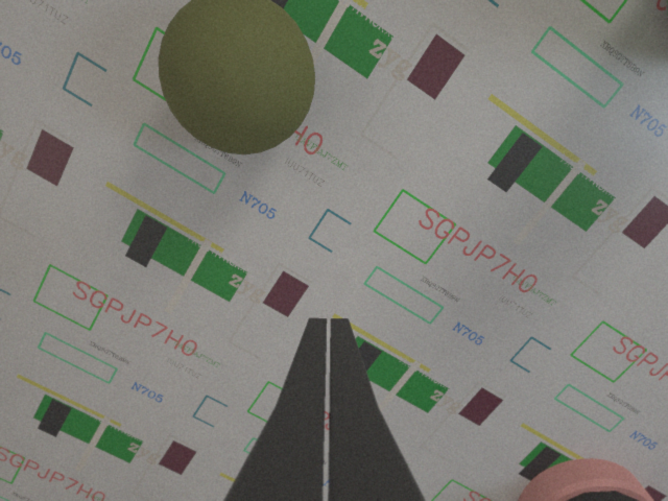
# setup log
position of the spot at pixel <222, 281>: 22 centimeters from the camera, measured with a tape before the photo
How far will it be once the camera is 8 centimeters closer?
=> 14 centimeters
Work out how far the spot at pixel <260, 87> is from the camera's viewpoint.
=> approximately 13.9 centimeters
